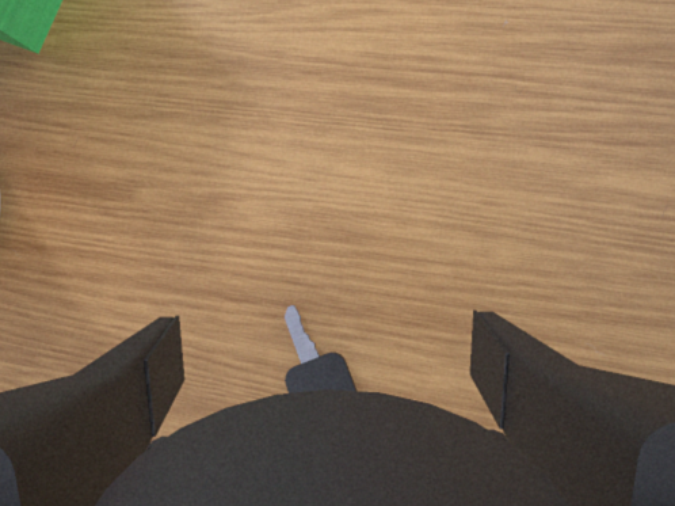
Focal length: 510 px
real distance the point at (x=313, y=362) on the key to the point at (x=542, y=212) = 9.6 centimeters.
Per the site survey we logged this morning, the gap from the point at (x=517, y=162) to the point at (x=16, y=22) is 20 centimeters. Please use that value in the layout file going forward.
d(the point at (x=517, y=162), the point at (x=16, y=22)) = 20 centimeters.
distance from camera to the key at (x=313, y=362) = 18 centimeters.
